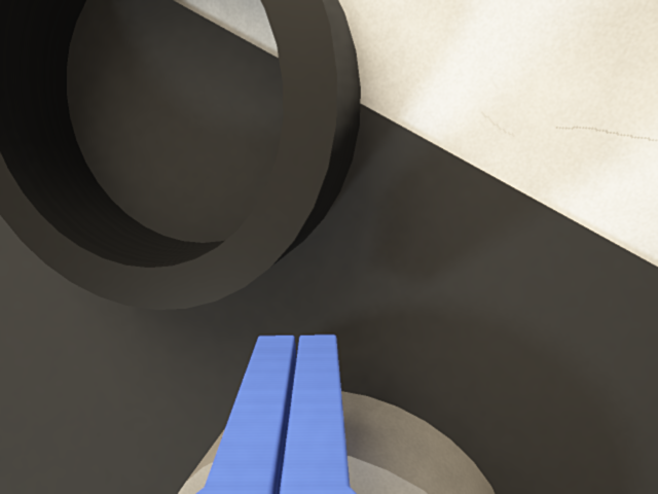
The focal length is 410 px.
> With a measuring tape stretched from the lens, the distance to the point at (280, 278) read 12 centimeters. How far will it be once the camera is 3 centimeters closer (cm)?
9
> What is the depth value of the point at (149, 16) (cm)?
11
